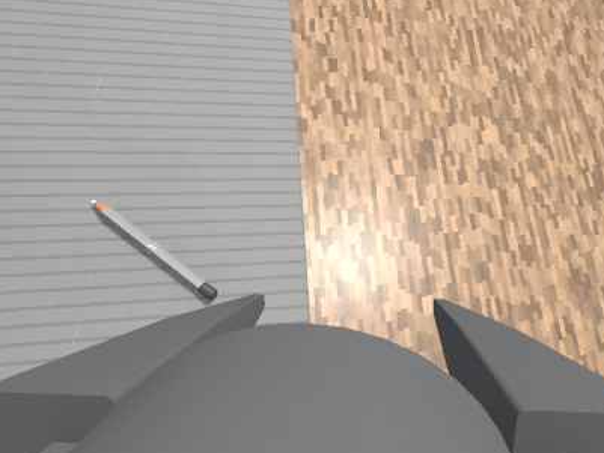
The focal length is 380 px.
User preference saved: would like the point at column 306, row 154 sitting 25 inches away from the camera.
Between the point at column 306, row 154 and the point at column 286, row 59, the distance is 31 inches.
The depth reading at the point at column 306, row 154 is 45 inches.
